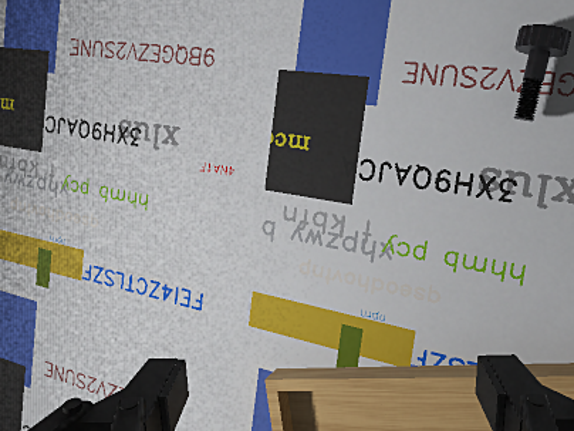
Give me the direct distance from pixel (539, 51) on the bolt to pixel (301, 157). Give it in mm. 112 millimetres
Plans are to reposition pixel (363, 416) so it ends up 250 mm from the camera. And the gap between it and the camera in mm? 236 millimetres
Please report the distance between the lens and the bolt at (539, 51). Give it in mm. 181 millimetres
